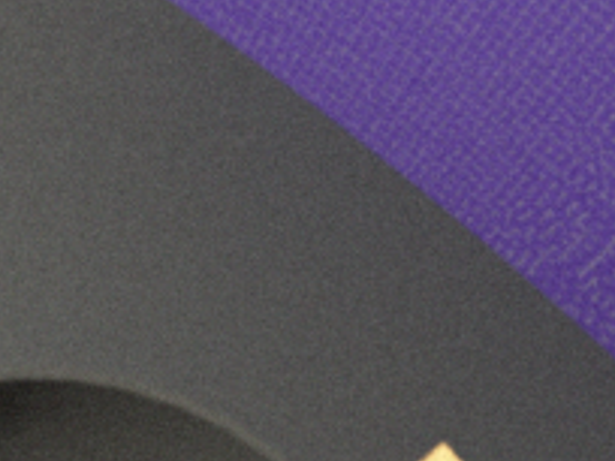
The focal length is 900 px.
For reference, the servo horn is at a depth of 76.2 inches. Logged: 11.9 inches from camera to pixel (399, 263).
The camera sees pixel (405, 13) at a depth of 18.7 inches.
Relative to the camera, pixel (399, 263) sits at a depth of 11.9 inches.
